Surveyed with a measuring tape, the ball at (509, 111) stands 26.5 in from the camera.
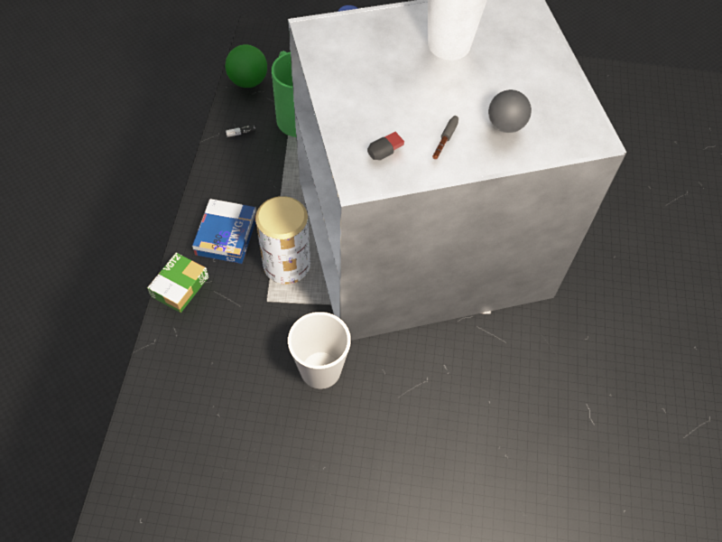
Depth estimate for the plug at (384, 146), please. 26.6 in
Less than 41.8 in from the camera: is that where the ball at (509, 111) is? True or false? true
